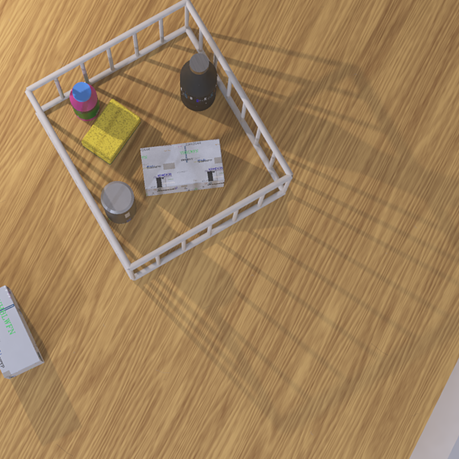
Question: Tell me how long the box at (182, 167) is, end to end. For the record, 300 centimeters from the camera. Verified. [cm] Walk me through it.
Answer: Depth ≈ 300.0 cm (your figure)
Edges: (143, 172), (221, 162)
Size in the image = √((221 - 143)² + (172 - 162)²) = 79 px
Focal length ≈ 1540 px
Actual size = depth × size in the image / focal length = 300.0 × 79 / 1540 = 15.4 cm
